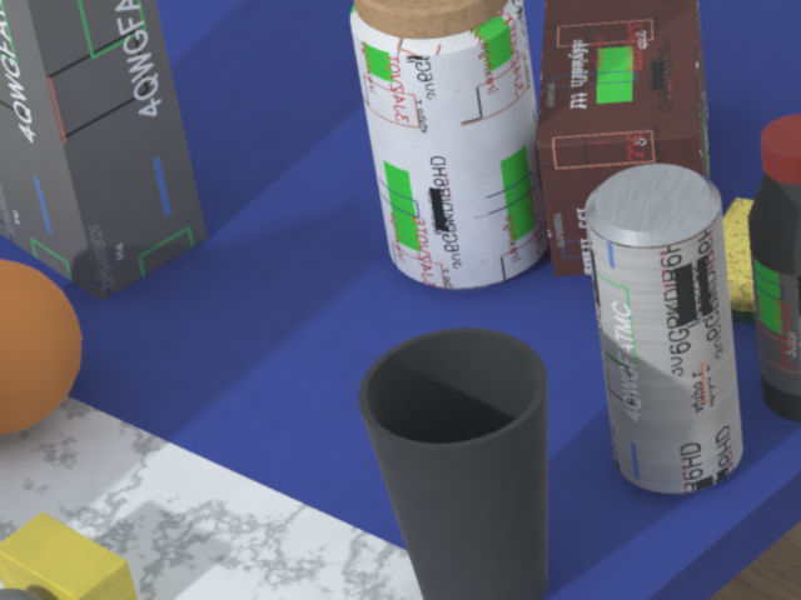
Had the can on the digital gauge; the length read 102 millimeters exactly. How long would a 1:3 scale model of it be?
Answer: 34 millimeters
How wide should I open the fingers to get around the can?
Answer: 38 millimeters
